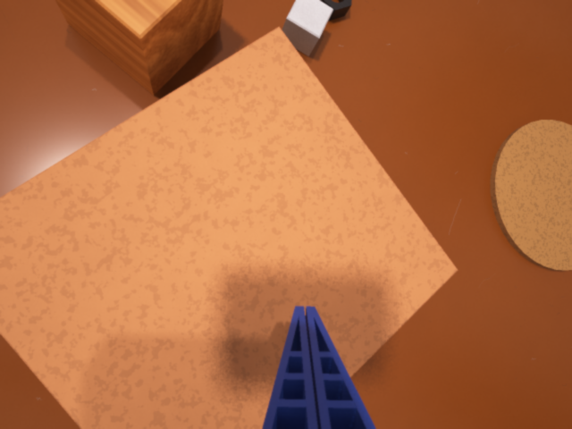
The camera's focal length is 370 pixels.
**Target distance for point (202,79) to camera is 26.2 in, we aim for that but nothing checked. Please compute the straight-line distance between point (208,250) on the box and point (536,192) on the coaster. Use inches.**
8.2 in

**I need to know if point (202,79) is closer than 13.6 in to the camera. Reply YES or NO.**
YES

